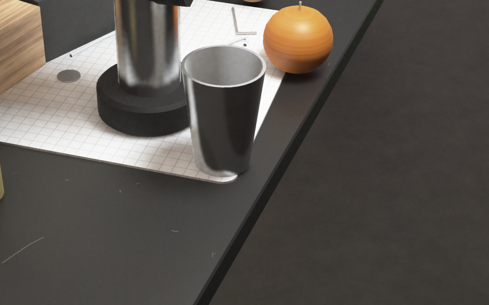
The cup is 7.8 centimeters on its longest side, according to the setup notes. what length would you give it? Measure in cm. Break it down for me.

Actual size ≈ 7.8 cm (as stated)
There's nothing to calculate: the length is 7.8 cm.
